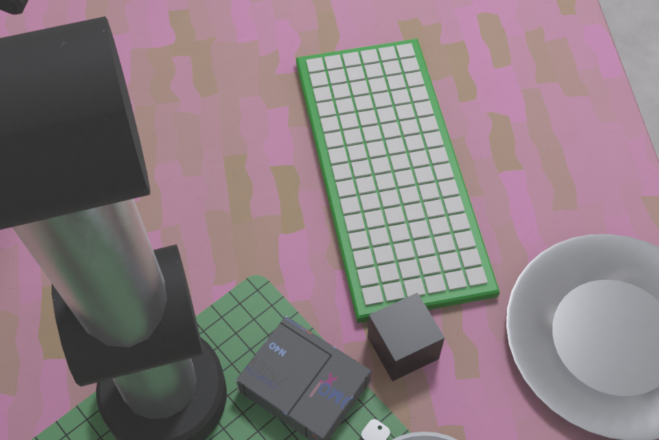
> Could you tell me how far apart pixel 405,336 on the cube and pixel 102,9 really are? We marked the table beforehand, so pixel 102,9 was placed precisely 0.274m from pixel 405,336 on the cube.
0.274m.
